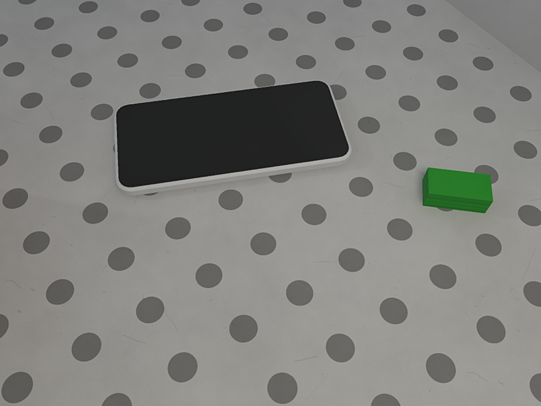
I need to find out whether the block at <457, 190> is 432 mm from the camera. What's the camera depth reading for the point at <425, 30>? 423 mm.
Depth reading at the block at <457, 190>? 321 mm.
